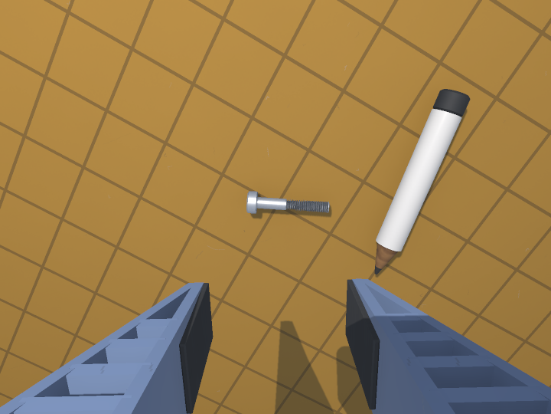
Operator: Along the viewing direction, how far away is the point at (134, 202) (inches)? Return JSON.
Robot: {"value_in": 7.6}
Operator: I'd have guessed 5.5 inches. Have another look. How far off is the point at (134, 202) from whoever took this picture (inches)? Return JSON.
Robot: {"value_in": 7.6}
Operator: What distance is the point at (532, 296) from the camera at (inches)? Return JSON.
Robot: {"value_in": 7.8}
